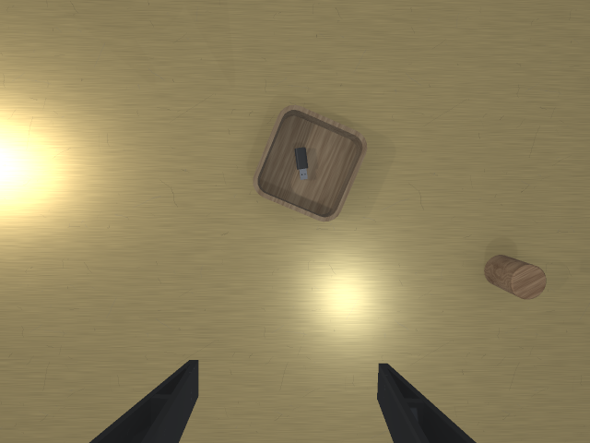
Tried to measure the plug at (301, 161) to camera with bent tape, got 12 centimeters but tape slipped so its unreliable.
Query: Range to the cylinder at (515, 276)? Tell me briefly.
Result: I'd estimate 36.8 centimeters.
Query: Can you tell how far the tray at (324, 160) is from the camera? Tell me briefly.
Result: Roughly 40 centimeters.
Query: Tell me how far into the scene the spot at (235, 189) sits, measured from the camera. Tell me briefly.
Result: Estimated at 40.5 centimeters.
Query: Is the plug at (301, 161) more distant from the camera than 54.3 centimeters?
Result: no
